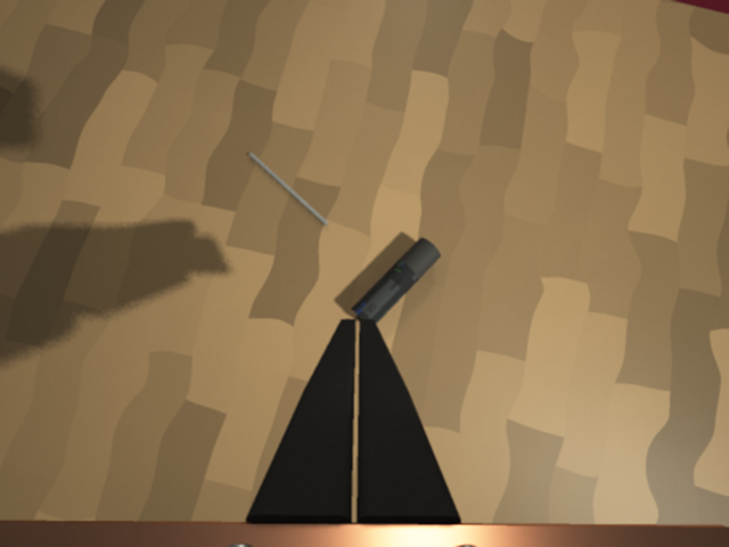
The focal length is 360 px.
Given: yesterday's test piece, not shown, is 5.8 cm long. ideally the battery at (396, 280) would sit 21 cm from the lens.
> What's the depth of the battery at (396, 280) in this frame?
22.1 cm
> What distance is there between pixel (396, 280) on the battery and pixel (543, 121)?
16.7 cm
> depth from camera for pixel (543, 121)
26.3 cm
